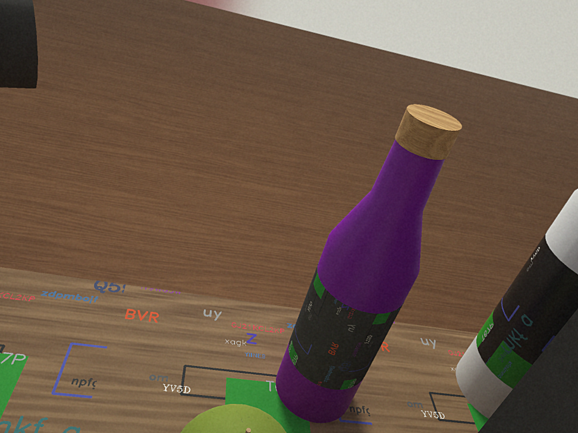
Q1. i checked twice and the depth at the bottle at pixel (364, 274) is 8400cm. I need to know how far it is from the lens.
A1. 8400cm can't be right. It looks like about 28.6cm.

